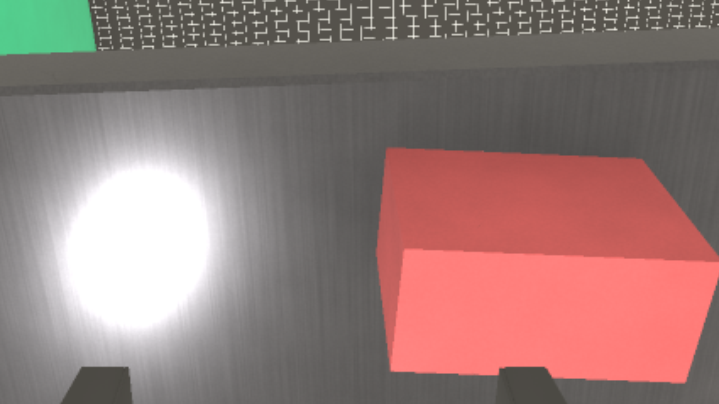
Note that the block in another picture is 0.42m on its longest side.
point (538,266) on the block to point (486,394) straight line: 0.095m
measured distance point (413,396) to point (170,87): 0.123m
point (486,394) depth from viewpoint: 0.267m
